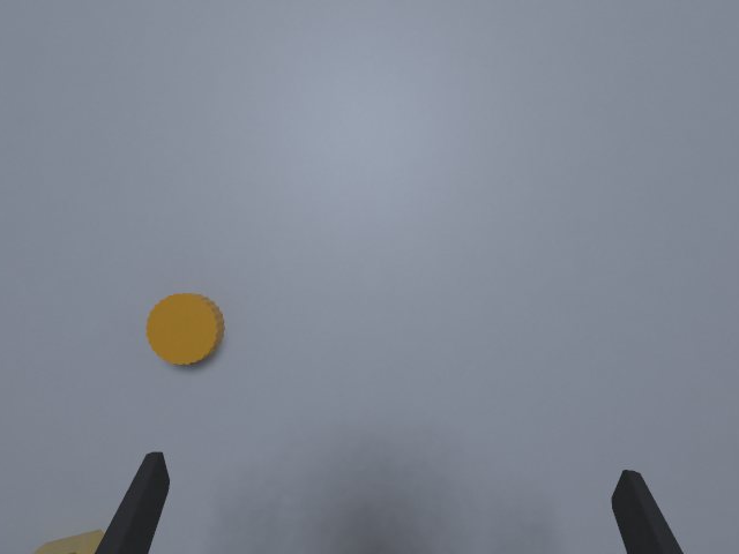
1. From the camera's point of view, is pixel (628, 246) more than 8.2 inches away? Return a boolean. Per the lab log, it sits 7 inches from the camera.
False
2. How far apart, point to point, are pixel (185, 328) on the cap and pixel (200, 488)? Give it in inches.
1.9 inches.
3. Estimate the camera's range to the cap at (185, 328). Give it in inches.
6.6 inches.
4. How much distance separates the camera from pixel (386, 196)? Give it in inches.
7 inches.
